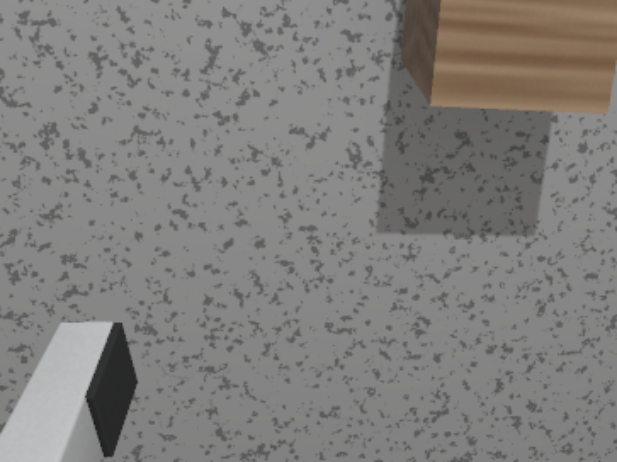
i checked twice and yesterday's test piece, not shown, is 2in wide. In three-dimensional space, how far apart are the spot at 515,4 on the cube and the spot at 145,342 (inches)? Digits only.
6.1
